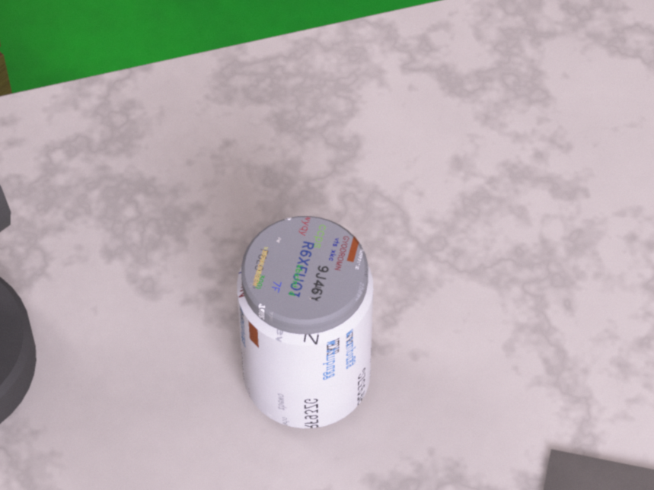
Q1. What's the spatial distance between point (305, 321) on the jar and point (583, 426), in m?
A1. 0.207m

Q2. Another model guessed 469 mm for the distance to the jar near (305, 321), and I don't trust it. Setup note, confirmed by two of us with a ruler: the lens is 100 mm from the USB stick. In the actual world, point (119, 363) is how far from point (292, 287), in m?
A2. Estimated: 0.168m.

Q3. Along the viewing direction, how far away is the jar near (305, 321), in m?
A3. Looks like 1.145m.

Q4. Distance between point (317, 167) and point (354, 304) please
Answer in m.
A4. I get 0.215m.

